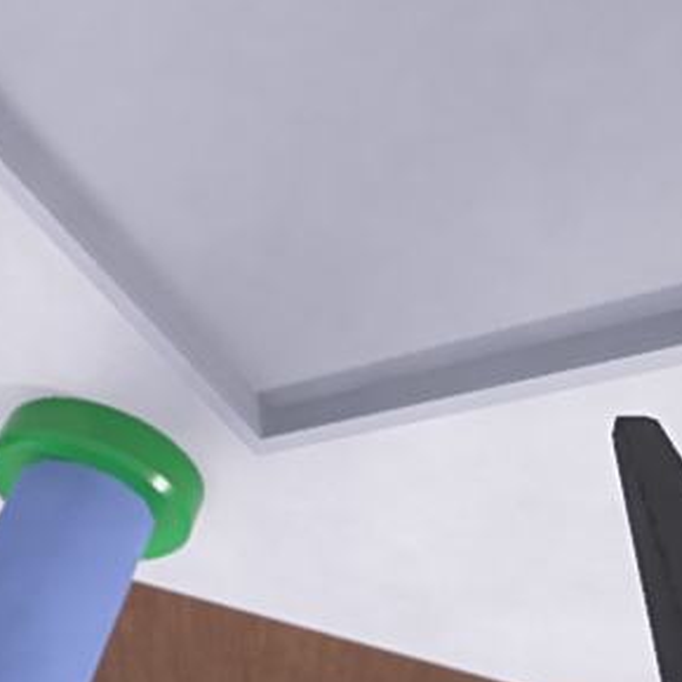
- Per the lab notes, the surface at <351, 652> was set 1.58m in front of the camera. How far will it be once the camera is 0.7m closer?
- 0.88m
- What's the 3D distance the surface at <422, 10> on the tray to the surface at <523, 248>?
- 0.065m
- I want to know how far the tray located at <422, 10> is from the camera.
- 0.209m
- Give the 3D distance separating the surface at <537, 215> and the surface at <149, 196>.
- 0.098m
